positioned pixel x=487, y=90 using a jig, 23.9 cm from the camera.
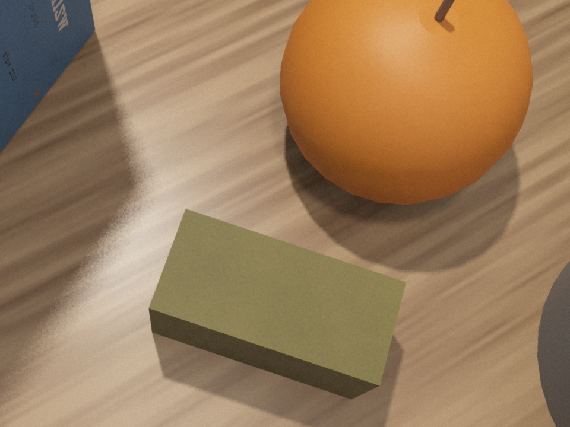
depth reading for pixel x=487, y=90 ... 23.9 cm.
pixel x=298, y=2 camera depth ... 32.7 cm.
